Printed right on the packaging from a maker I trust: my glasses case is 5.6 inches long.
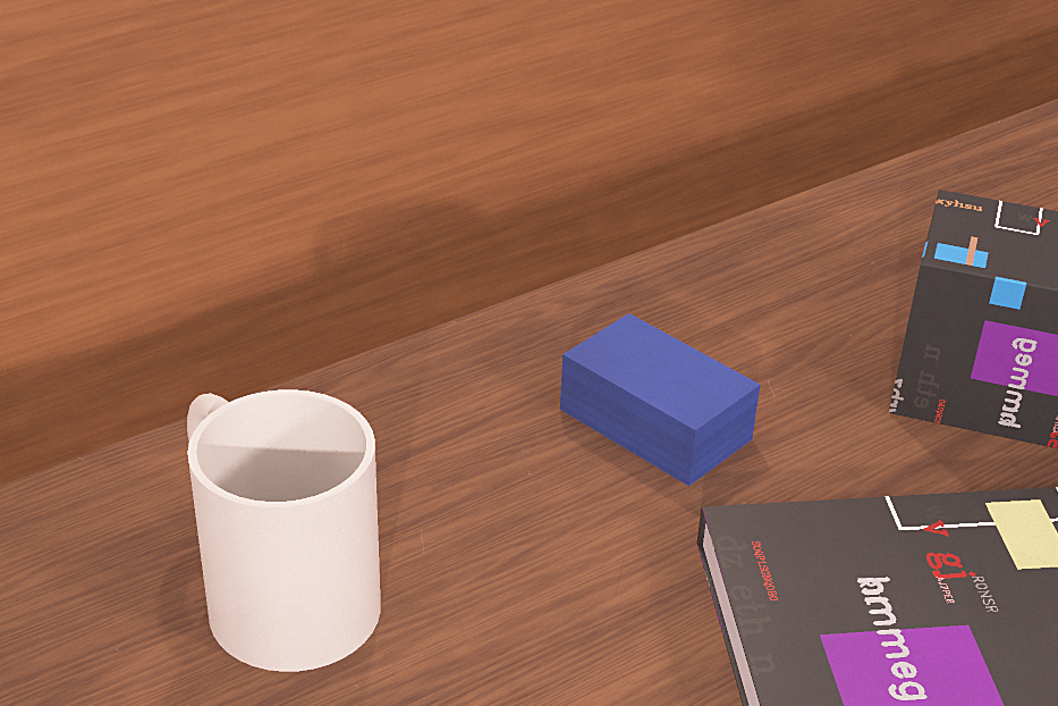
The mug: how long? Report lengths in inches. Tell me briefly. Around 4.1 inches long.
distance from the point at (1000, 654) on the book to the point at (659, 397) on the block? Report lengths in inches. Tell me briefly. Roughly 7.1 inches.
